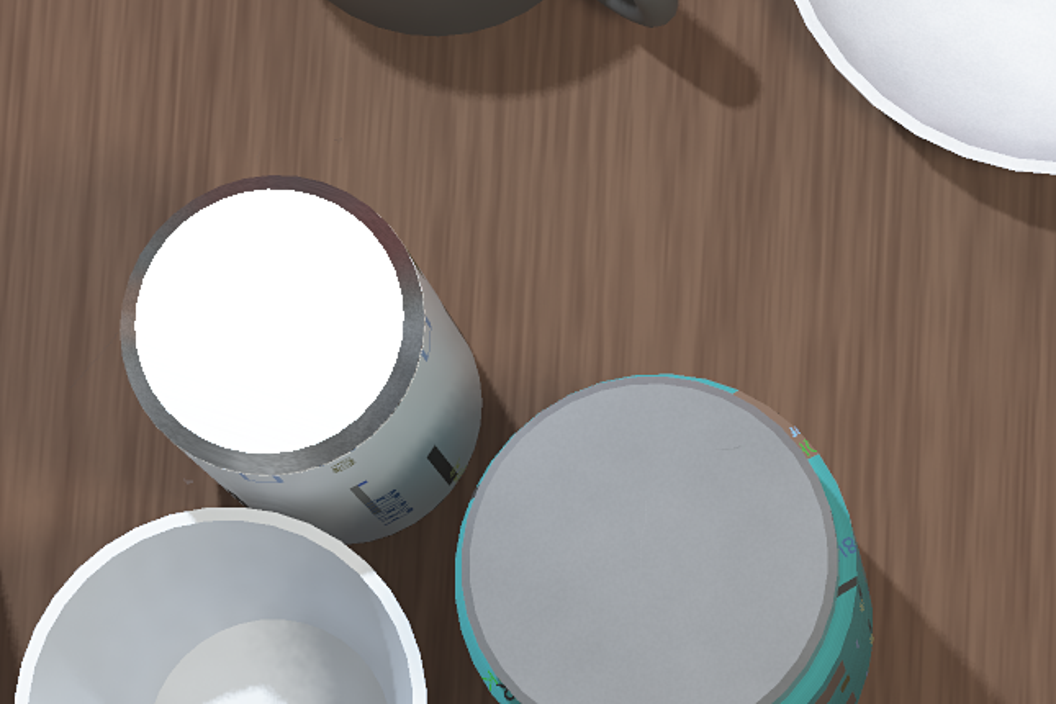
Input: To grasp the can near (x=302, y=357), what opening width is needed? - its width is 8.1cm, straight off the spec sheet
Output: 8.1cm
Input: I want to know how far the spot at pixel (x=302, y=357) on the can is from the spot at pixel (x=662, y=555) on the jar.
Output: 11.6cm
